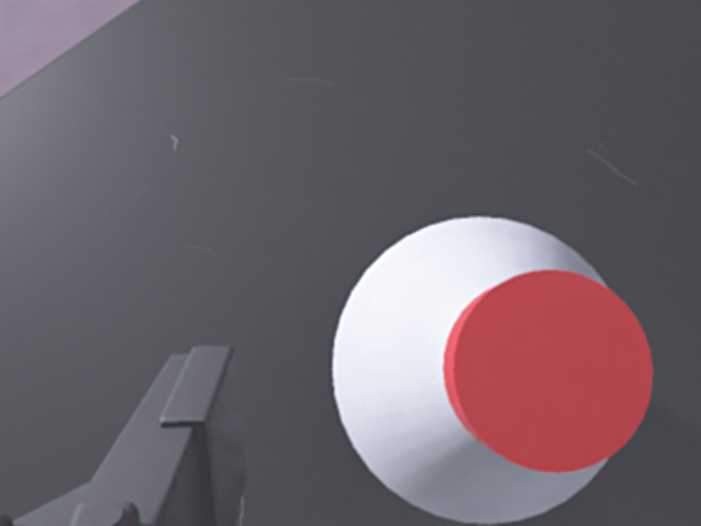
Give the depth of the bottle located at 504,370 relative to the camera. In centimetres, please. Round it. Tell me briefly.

Approximately 12 cm.

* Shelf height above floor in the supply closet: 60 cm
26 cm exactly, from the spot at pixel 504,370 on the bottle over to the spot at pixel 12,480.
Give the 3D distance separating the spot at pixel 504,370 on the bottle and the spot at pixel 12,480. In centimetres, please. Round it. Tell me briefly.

From what you told me, 26 cm.

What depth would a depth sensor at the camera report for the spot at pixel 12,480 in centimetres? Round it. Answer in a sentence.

That's 31 cm.

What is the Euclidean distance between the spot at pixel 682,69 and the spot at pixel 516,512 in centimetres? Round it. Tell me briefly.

24 cm

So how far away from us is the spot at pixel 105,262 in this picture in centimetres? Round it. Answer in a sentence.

That's 33 cm.

